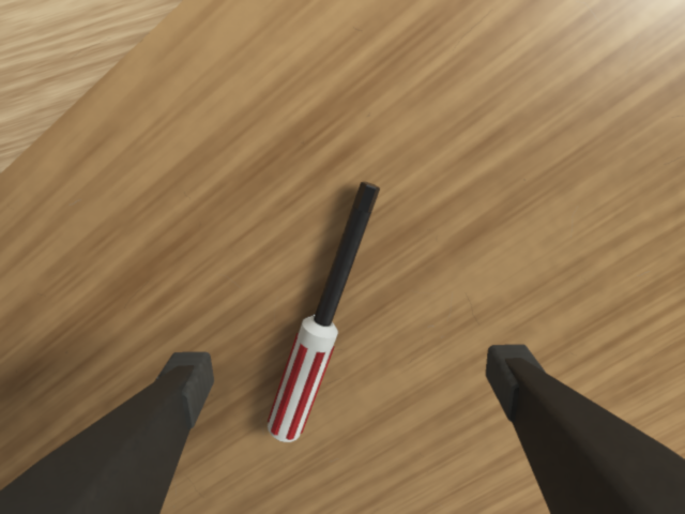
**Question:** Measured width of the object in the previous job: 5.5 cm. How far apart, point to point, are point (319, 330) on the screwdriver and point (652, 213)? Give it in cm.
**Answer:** Somewhere around 14.5 centimetres.

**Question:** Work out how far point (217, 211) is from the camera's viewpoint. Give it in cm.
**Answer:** It's 17.7 centimetres away.

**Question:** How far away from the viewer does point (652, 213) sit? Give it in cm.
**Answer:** 18 centimetres, roughly.

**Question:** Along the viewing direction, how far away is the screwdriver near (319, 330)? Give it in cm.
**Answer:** It's 18 centimetres away.

